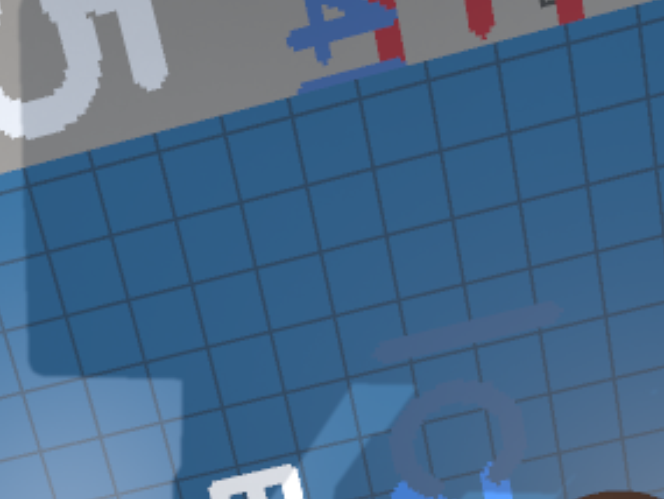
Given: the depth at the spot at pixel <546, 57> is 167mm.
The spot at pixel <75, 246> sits 151mm from the camera.
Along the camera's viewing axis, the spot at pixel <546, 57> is 167mm out.
